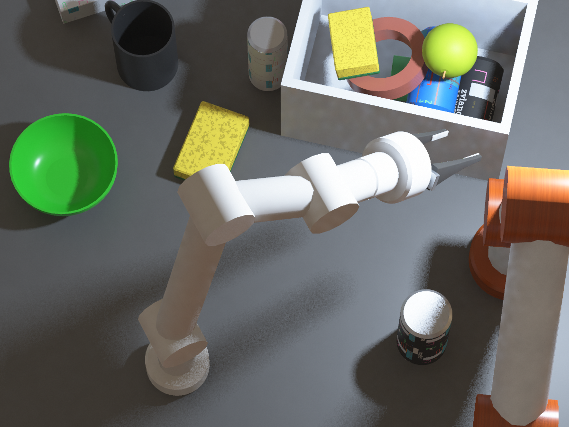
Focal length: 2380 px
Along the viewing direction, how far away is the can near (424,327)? Roughly 9.9 ft
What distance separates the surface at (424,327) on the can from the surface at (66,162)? Roughly 1.8 ft
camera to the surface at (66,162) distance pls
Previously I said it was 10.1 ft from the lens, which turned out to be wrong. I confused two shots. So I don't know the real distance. Roughly 10.5 ft
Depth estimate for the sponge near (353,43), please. Roughly 10.2 ft
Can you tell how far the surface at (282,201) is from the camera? Roughly 8.8 ft
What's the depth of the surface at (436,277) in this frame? Roughly 10.4 ft
